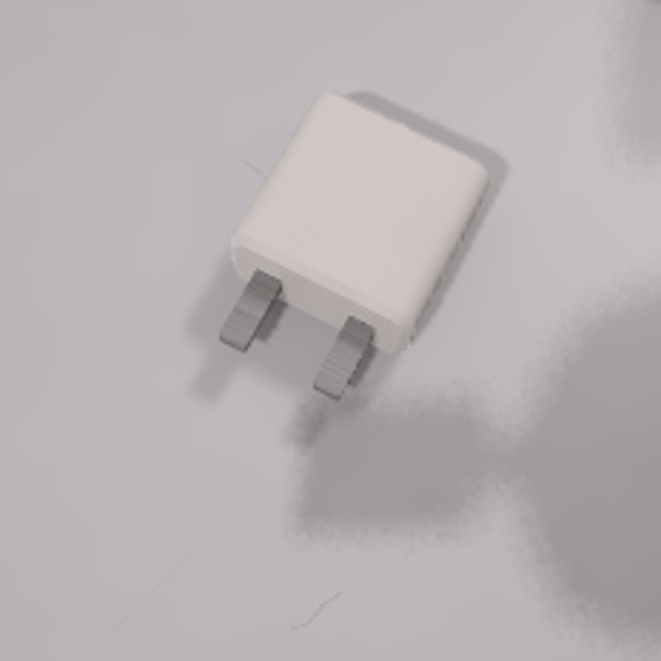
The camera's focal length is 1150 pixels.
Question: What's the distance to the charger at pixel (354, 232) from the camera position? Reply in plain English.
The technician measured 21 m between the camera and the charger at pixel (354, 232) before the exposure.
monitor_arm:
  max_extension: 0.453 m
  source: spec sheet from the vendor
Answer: It looks closer to 0.236 m, so I'd double-check that 21 m.

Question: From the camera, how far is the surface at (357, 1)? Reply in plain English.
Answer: Maybe 0.283 m.

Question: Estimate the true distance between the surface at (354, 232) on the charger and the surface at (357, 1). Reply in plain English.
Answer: approx 0.077 m

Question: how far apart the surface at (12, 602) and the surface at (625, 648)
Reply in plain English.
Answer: Roughly 0.123 m in a straight line.

